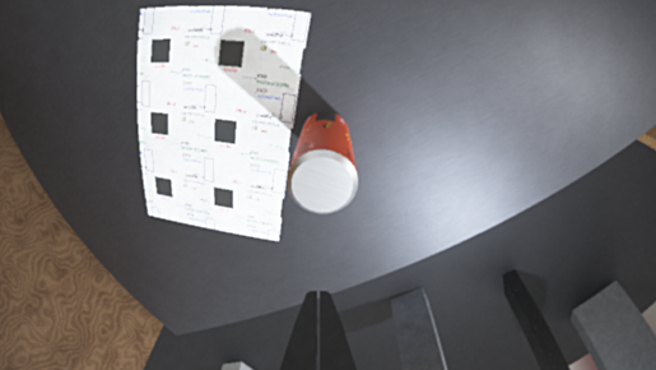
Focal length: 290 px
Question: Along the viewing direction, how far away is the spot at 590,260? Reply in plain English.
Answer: It's roughly 1505 millimetres from the lens.

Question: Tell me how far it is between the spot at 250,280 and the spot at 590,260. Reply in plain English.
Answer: roughly 2409 millimetres

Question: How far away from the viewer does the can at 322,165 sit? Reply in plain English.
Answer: Its depth is about 204 millimetres.

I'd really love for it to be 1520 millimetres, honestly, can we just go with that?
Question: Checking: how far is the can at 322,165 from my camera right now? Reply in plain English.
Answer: I'd say 204 millimetres.

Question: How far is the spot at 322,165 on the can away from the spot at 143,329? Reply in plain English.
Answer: About 692 millimetres, straight-line.

